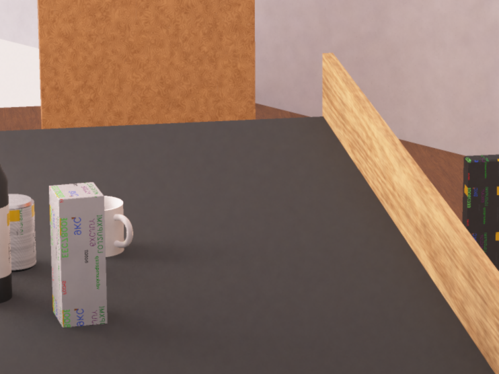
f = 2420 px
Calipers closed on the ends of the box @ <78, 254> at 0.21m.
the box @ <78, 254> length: 0.21m.
